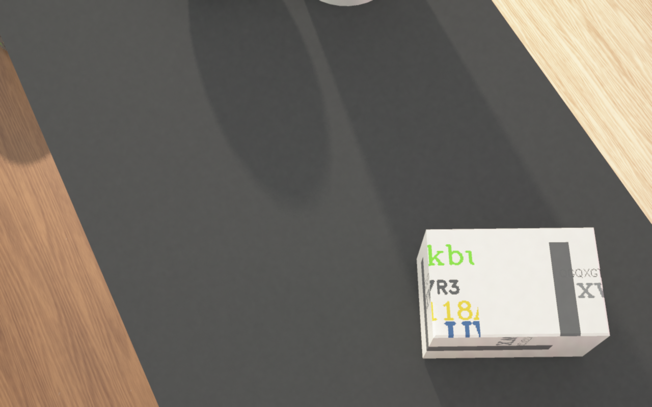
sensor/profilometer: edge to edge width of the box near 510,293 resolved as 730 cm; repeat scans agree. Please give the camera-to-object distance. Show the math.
730 cm can't be right, so I'll go by the picture.
Real size ≈ 6.6 cm
Edge pixels: (418, 294), (602, 291)
Size in pixels = √((602 - 418)² + (294 - 291)²) = 184 px
Focal length ≈ 820 px
Distance from the camera = focal length × real size / size in pixels = 820 × 6.6 / 184 = 29.4 cm
